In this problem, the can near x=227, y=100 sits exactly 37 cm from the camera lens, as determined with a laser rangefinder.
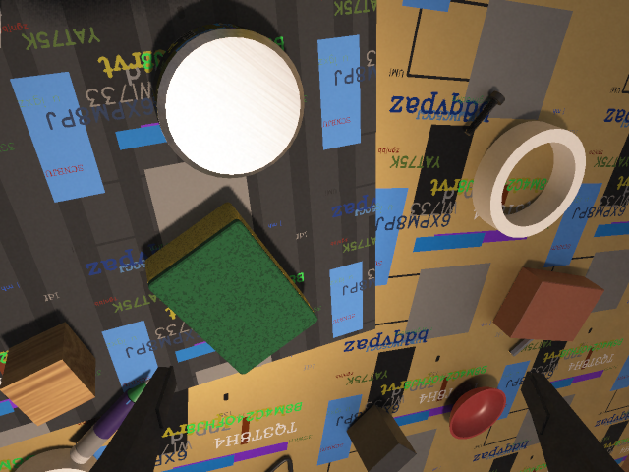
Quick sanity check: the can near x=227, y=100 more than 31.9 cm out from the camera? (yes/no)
Yes
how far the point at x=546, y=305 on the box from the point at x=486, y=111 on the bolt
Roughly 29.9 cm
